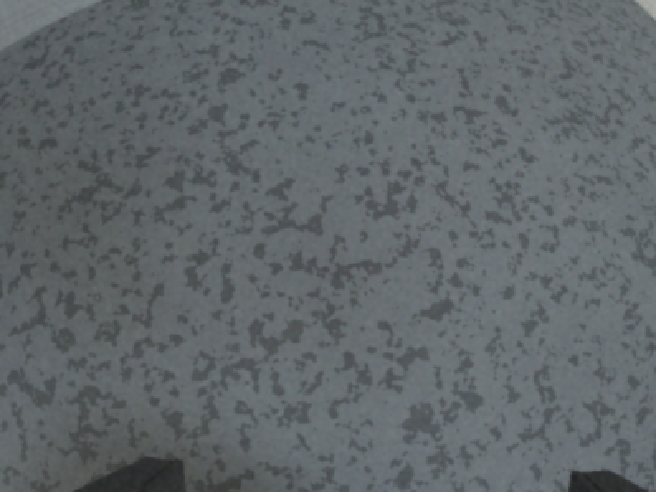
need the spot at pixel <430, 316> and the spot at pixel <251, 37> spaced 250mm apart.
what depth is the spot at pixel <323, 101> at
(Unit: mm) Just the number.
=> 248
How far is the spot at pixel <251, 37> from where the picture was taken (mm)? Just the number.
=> 264
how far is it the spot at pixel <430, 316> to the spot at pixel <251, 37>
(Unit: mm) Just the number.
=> 182
